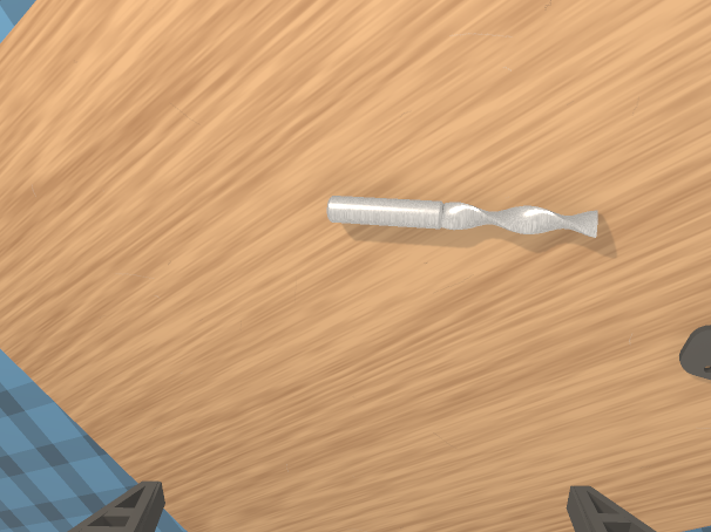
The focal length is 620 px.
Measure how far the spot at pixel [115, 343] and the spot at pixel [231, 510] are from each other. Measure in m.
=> 0.148m
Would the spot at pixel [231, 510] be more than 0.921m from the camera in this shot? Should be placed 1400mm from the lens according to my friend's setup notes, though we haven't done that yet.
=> No
